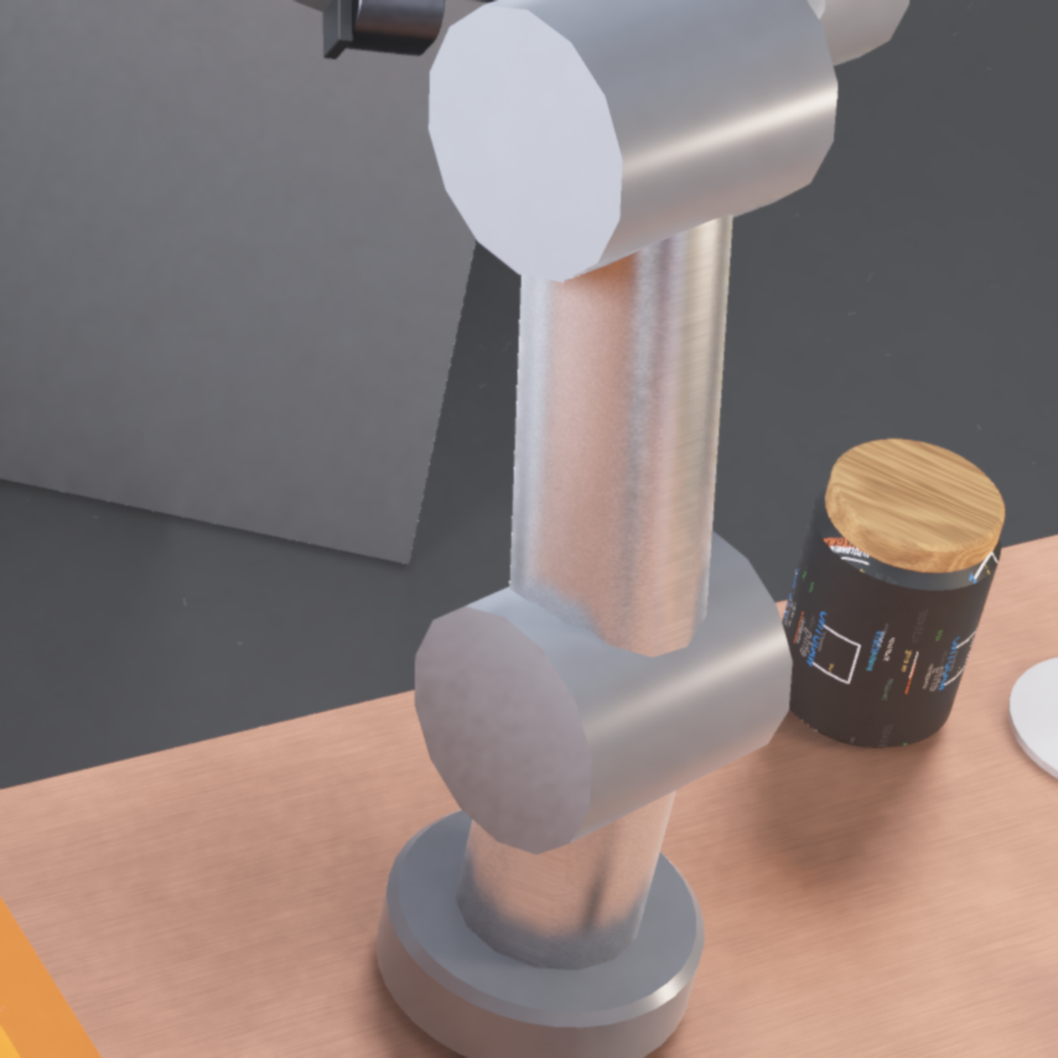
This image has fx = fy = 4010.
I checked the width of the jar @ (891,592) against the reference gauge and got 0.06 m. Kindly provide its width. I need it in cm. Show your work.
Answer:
True span = 6.0 cm (as stated)
There's nothing to calculate: the width is 6.0 cm.
